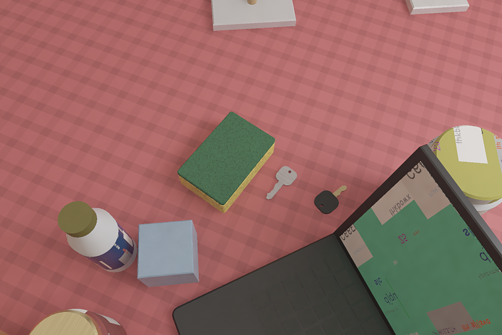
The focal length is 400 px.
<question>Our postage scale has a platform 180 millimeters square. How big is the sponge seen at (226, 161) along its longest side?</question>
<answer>Along its longest axis, the sponge seen at (226, 161) measures 114 millimeters.</answer>
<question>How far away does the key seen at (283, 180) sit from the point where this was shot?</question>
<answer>The key seen at (283, 180) has a depth from the camera of 510 millimeters.</answer>
